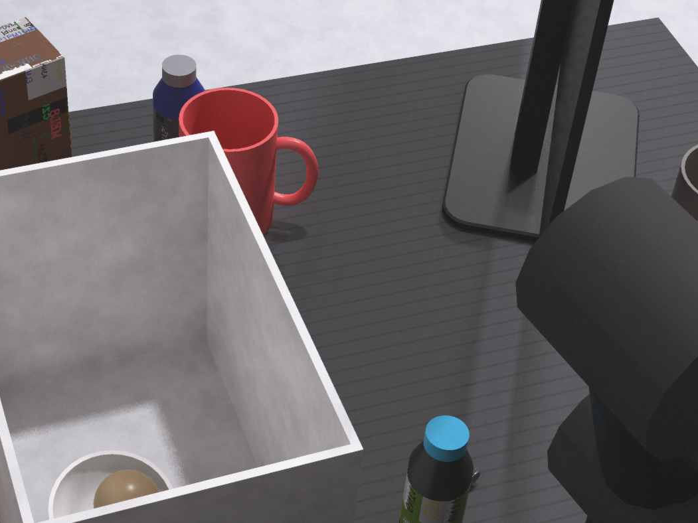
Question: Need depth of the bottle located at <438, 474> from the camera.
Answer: 104.5 cm

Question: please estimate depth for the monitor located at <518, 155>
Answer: 139.1 cm

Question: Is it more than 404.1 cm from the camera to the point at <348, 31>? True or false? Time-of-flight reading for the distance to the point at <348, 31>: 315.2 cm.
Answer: false

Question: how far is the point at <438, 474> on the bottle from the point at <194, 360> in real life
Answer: 27 cm

